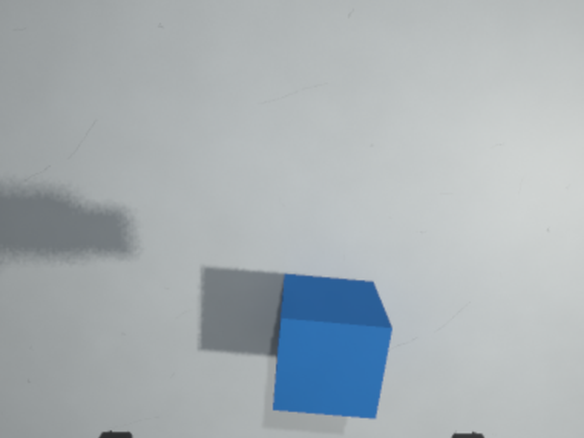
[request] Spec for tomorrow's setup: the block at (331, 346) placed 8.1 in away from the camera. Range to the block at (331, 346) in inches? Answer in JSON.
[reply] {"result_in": 6}
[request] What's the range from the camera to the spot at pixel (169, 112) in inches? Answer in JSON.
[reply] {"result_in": 6.6}
